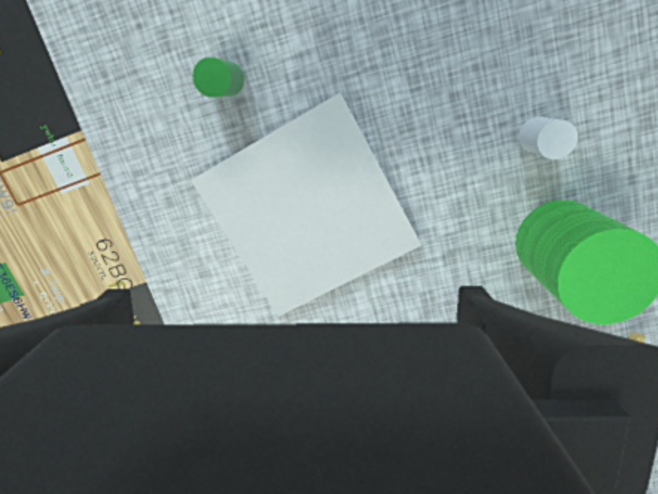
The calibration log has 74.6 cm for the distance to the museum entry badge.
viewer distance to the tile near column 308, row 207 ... 23 cm
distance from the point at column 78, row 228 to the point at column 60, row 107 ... 6.2 cm
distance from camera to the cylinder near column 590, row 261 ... 19 cm
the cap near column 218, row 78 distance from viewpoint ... 19.4 cm
